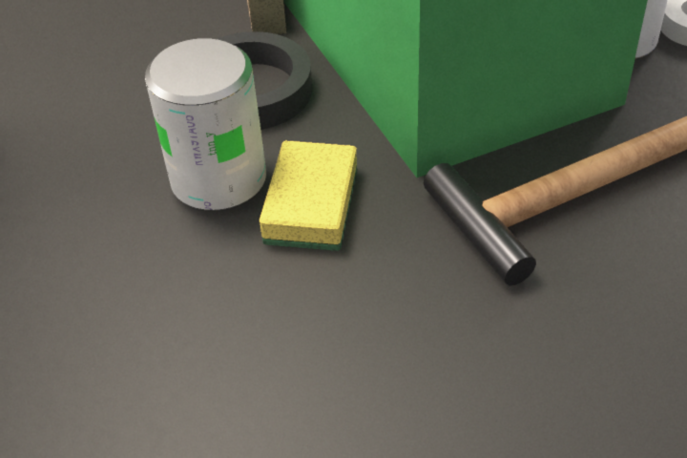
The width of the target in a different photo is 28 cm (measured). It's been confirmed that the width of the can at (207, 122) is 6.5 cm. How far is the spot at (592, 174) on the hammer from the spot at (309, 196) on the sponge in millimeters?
192
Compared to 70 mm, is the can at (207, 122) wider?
No
